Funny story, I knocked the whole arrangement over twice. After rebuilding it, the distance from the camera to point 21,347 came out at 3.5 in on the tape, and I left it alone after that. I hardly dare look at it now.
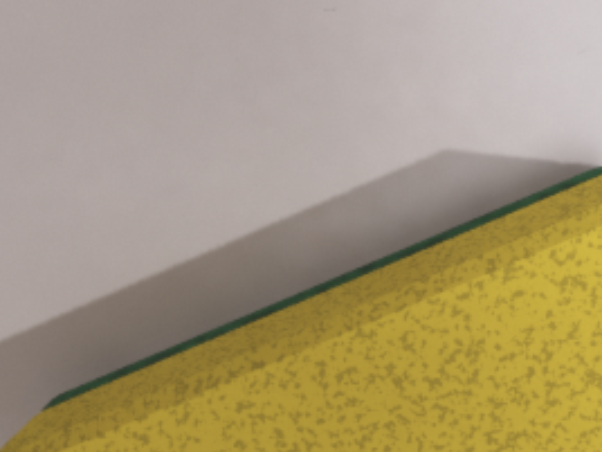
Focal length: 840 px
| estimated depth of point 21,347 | 3.5 in |
